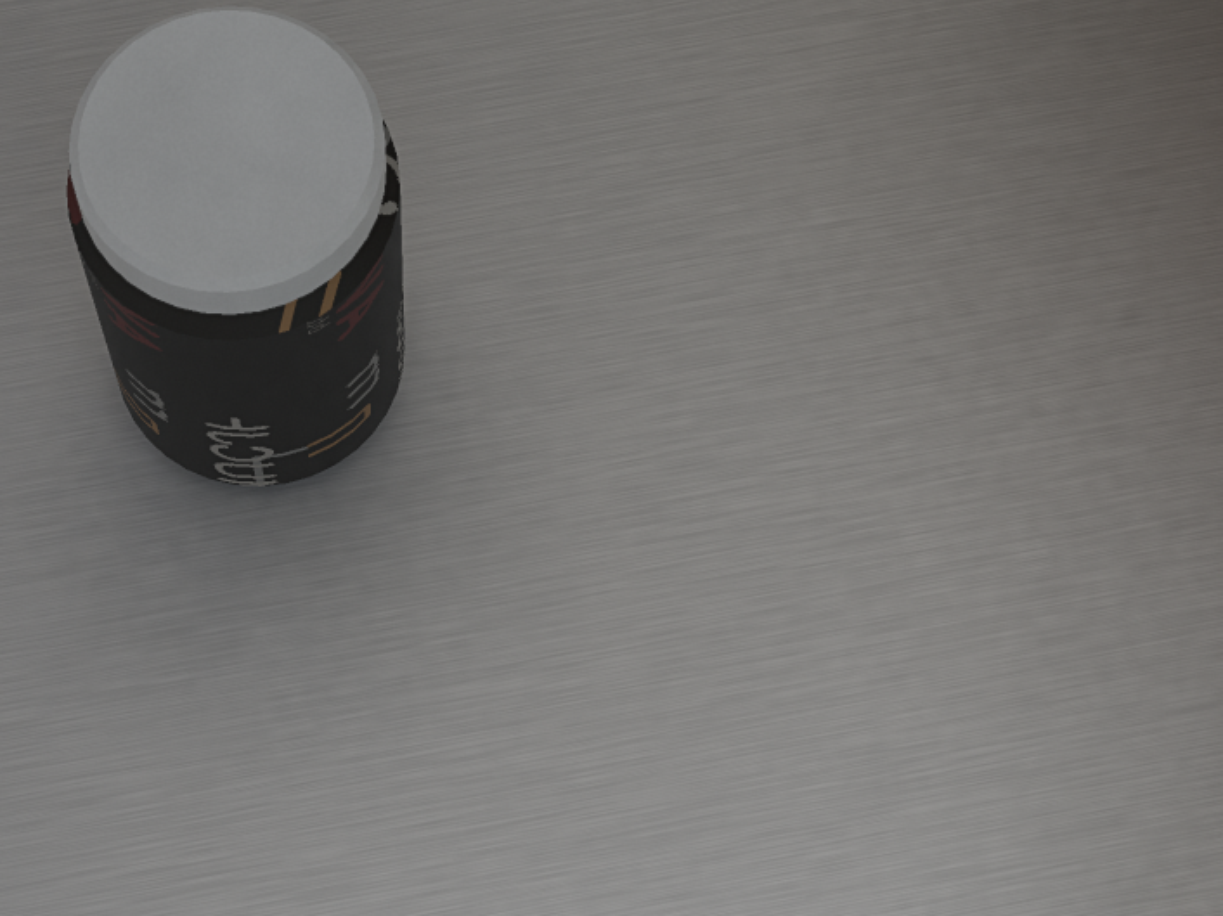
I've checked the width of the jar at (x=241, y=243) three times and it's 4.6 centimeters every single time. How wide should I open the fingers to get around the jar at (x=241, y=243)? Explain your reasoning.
Physical size = 4.6 cm, as given
There's nothing to calculate: the width is 4.6 cm.
